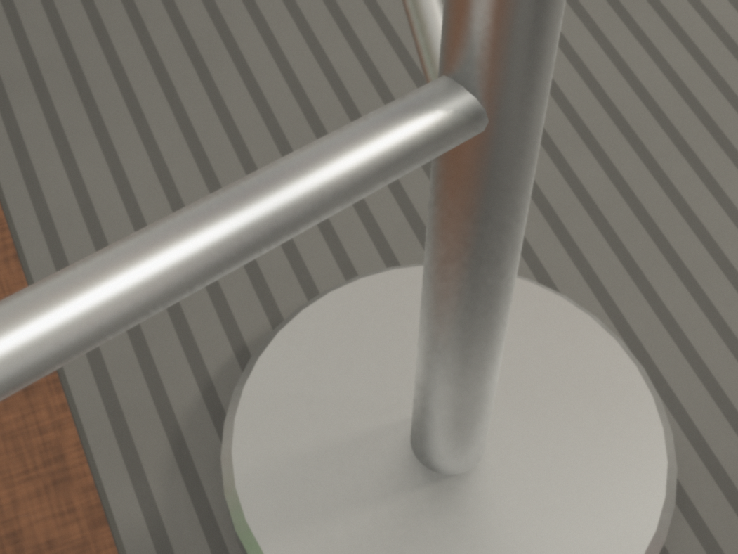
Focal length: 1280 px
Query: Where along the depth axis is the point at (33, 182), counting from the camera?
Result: 39.4 cm
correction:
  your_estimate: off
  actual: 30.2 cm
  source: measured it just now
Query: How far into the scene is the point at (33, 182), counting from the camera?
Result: 30.2 cm
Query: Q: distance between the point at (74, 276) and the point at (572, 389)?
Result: 14.8 cm
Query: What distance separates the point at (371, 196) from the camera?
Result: 30 cm
